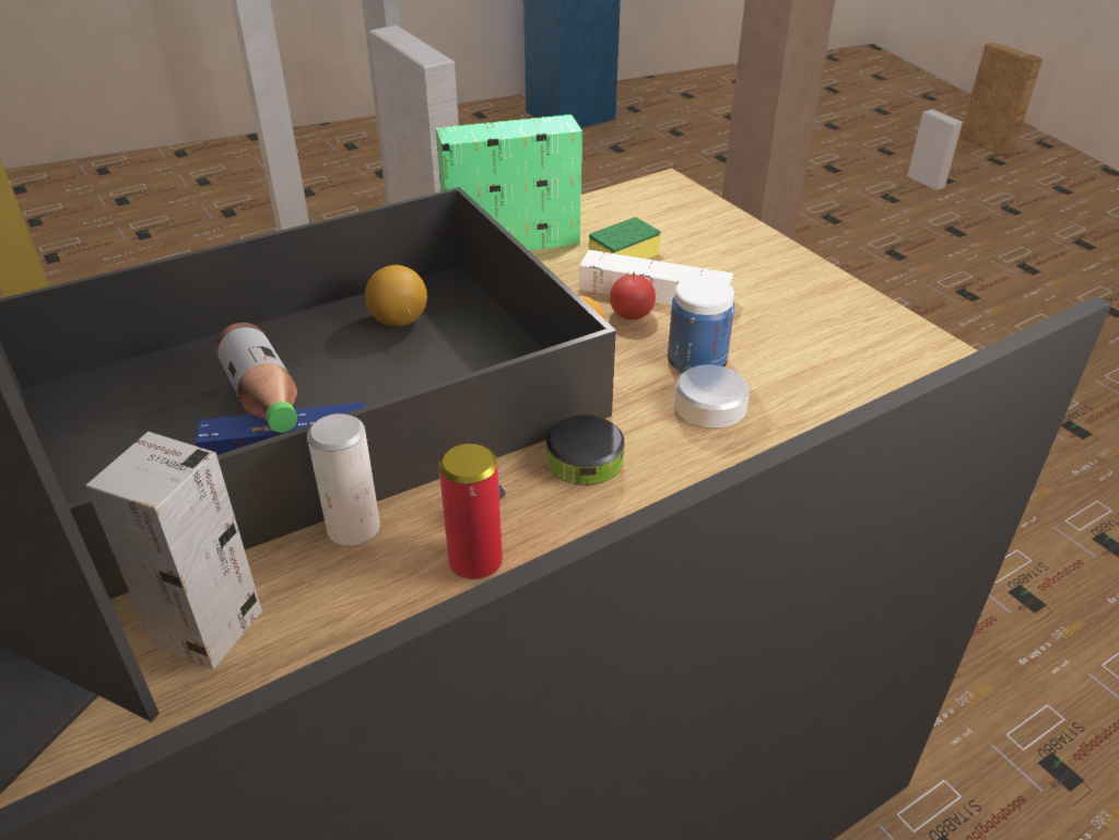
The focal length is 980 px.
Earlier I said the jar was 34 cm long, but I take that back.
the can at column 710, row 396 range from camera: 111.1 cm
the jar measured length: 10.8 cm
